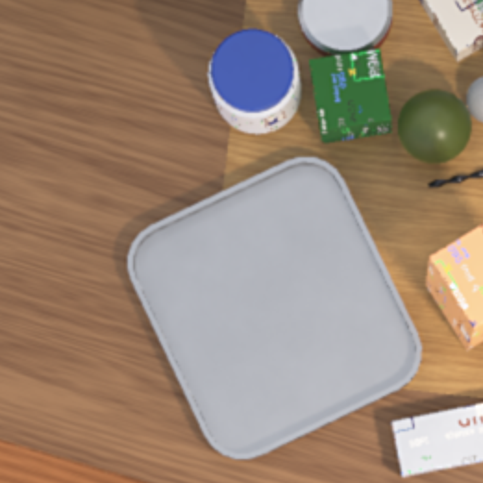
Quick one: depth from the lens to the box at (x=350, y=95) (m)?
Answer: 2.28 metres.
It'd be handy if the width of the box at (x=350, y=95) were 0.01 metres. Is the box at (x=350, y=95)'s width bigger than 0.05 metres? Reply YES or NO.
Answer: YES.
